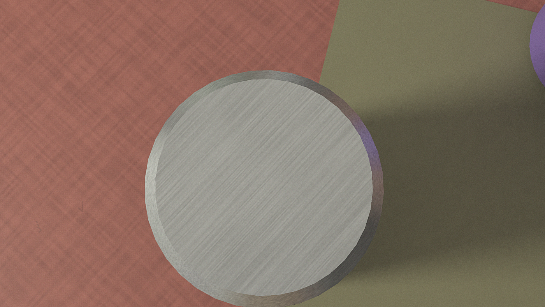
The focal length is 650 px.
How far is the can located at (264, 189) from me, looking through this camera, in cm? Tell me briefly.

About 19.6 cm.

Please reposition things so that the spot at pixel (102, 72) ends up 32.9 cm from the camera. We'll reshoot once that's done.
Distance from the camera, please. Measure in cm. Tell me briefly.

Somewhere near 31.6 cm.

